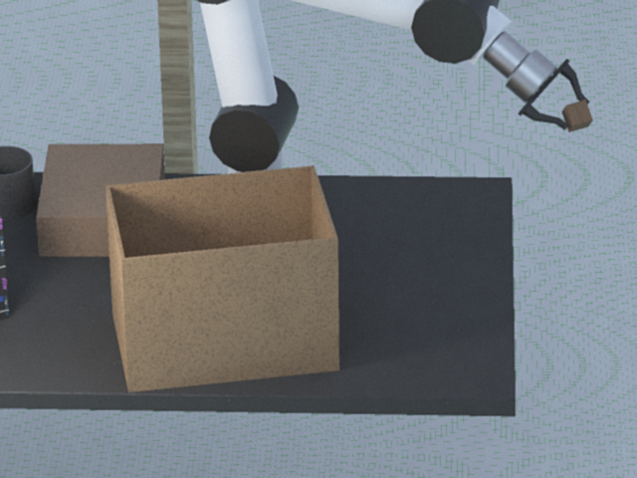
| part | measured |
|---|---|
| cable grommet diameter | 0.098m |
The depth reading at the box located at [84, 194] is 4.8m.
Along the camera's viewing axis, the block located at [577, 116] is 4.6m out.
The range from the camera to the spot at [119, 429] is 5.6m.
